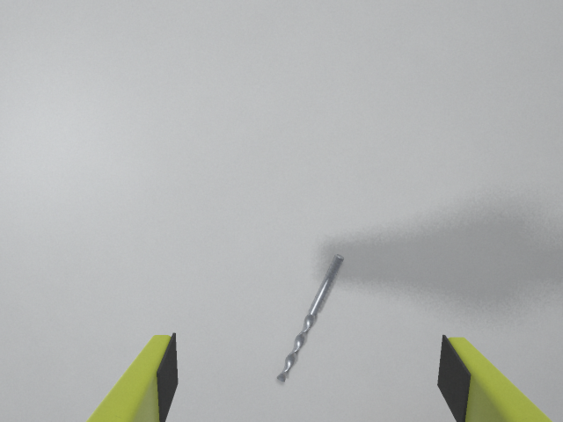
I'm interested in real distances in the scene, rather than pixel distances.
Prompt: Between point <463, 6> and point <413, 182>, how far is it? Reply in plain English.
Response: 75 millimeters

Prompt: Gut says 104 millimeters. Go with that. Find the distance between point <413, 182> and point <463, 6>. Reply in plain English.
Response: The distance is about 75 millimeters.

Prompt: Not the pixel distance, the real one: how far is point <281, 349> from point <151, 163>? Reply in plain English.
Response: Roughly 108 millimeters in a straight line.

